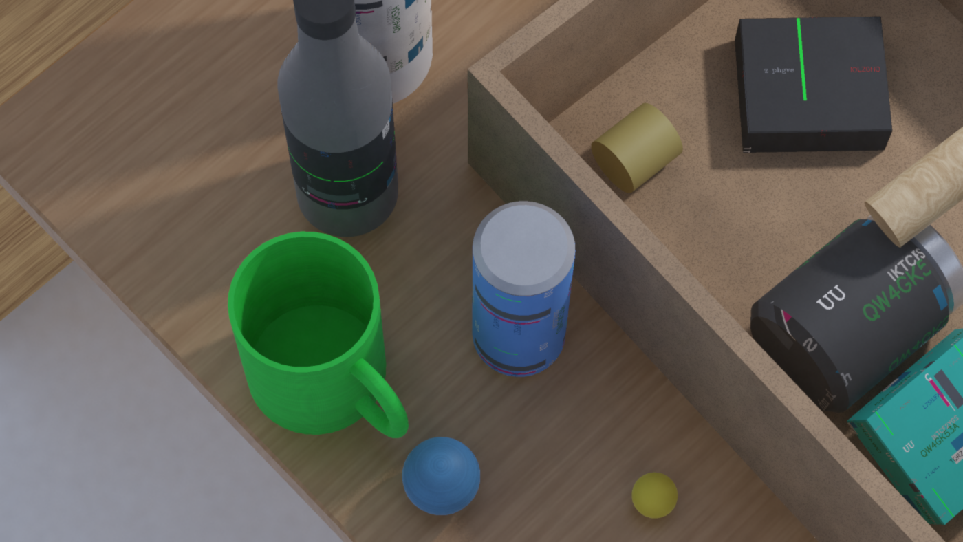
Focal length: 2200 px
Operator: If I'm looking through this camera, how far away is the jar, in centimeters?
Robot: Around 118.1 cm
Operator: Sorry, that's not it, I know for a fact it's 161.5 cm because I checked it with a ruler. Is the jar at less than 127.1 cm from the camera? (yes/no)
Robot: No
